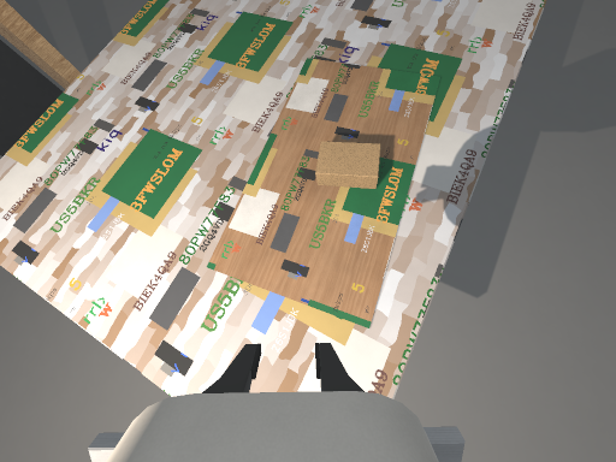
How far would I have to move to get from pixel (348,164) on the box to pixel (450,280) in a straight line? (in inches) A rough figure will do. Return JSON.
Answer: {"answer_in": 33}
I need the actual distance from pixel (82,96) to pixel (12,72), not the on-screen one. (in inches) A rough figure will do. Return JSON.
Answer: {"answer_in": 53}
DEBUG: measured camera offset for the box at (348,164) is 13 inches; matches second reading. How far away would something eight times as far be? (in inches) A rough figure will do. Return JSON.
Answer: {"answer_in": 104}
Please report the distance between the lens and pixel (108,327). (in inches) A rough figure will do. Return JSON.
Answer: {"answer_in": 13}
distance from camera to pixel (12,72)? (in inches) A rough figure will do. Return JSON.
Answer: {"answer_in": 50}
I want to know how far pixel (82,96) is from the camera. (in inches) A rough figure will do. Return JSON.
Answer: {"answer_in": 19}
